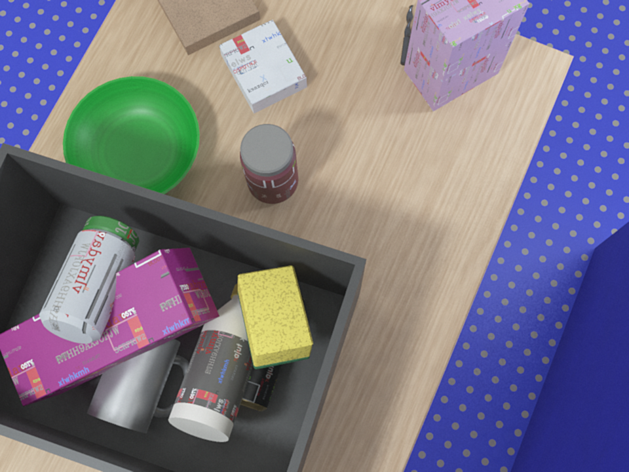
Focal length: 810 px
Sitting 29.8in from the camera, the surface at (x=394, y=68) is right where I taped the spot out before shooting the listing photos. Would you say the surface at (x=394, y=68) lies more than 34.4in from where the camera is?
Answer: No
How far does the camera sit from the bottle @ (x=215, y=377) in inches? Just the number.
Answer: 23.3
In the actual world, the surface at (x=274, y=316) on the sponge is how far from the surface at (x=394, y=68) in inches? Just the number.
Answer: 11.5
